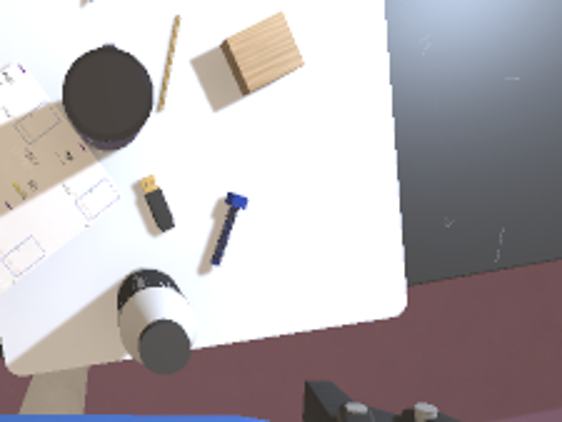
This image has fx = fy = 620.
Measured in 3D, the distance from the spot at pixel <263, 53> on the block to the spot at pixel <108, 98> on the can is 17 centimeters.
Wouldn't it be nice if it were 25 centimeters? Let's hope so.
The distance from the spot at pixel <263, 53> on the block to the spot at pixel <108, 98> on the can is 17 centimeters.
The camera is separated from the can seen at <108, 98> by 35 centimeters.
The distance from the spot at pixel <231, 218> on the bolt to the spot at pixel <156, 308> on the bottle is 14 centimeters.
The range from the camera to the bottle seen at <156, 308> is 37 centimeters.
